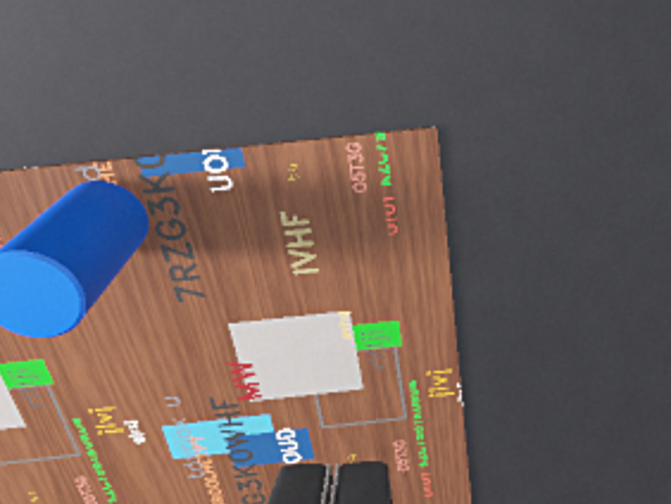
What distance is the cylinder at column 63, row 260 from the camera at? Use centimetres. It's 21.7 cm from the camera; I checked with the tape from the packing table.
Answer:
21.7 cm
